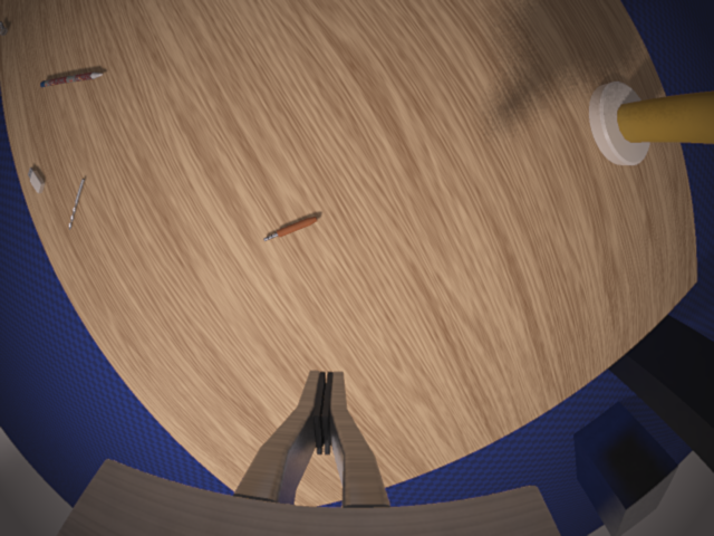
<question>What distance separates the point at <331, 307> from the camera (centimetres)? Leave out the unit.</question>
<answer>27.3</answer>
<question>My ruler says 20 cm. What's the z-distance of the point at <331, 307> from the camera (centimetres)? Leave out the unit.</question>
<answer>20</answer>
